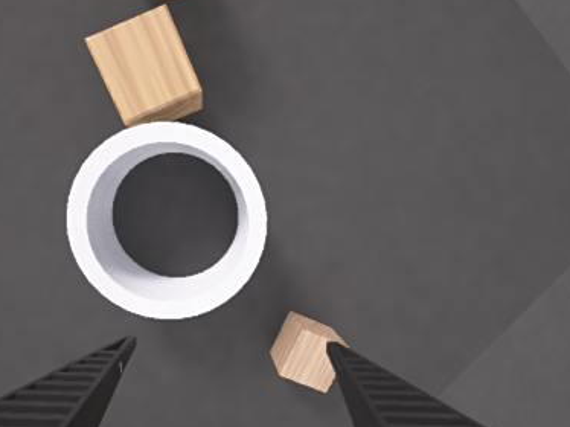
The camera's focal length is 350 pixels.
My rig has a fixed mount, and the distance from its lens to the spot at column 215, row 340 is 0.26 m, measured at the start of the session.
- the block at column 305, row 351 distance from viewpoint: 0.238 m.
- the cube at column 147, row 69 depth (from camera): 0.194 m.
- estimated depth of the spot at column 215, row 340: 0.26 m.
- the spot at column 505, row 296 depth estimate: 0.316 m.
